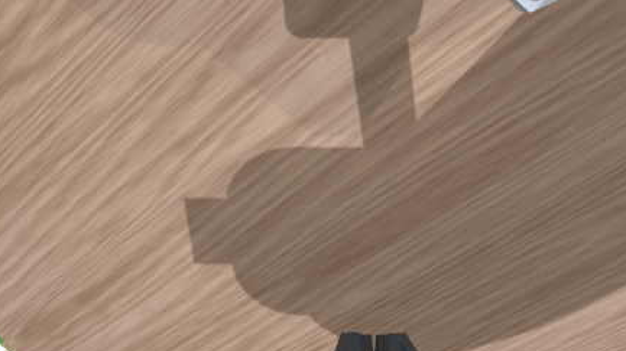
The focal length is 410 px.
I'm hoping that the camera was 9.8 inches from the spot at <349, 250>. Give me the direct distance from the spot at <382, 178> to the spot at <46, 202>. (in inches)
4.8 inches
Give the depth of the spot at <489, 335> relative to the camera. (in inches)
Estimated at 6.8 inches.
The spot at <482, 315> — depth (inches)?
I'd say 6.6 inches.
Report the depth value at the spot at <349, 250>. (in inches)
6.2 inches.
